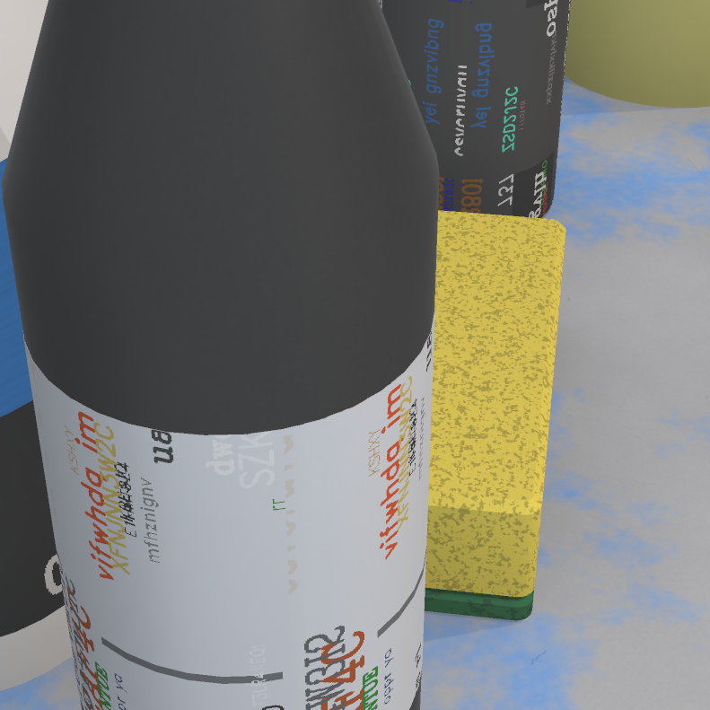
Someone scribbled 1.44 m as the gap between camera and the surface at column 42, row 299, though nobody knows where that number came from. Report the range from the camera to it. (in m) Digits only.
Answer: 0.22
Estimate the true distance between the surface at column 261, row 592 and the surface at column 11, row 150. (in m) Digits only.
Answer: 0.07
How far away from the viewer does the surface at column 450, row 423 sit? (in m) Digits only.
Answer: 0.35
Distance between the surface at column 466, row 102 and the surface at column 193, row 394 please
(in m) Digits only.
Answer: 0.23
